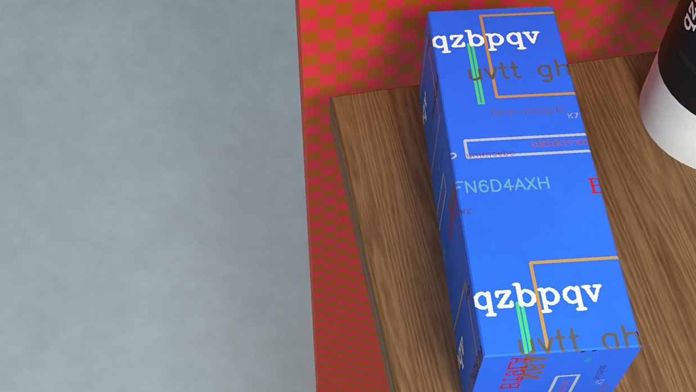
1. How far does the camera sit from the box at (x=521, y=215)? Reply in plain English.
Its depth is about 44 cm.
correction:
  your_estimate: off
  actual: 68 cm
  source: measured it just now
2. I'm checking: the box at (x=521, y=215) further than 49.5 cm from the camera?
yes
